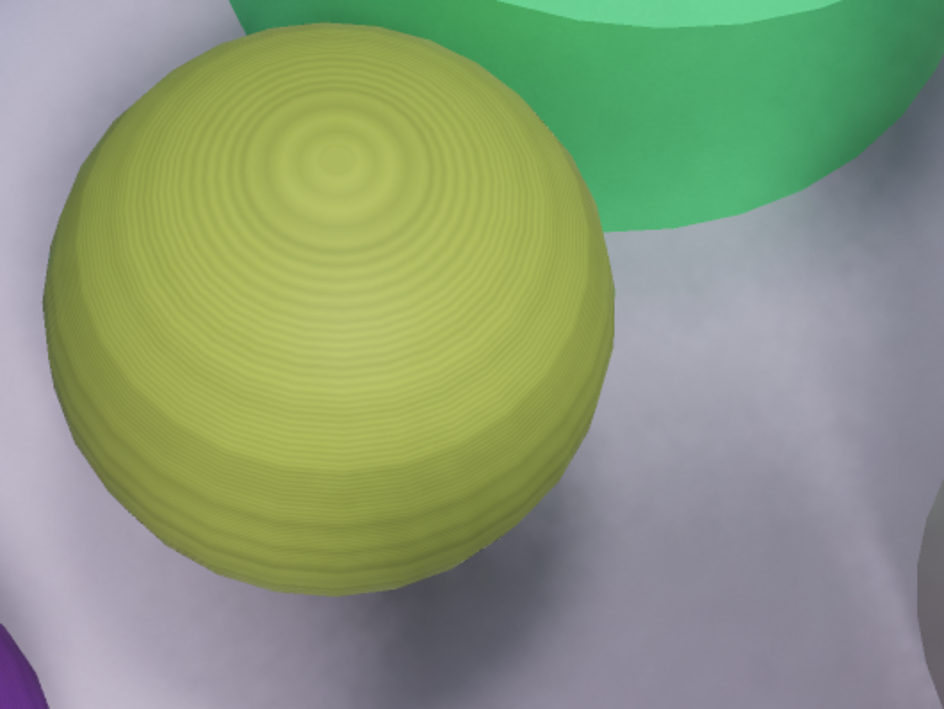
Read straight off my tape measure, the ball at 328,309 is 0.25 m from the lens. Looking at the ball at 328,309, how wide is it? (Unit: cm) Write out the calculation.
Depth ≈ 25.0 cm (as stated)
Edge pixels: (114, 496), (544, 124)
Apparent size = √((544 - 114)² + (496 - 124)²) = 569 px
Focal length ≈ 2230 px
Physical size = depth · apparent size / focal length = 25.0 · 569 / 2230 = 6.4 cm
